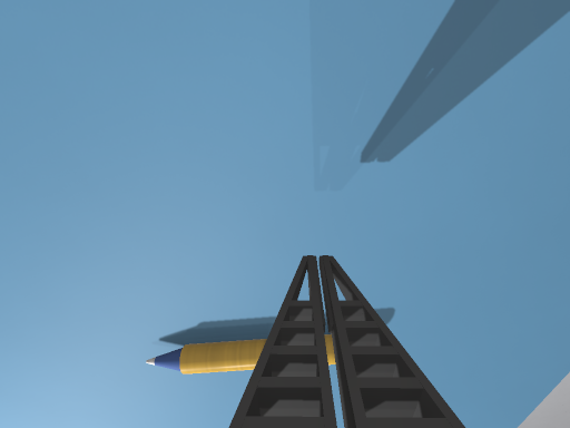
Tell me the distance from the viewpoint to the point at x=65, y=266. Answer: around 5.4 inches
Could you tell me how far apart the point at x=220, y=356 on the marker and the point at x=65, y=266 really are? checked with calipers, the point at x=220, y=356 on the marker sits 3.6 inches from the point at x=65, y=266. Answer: 3.6 inches
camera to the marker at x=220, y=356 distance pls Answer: around 6 inches
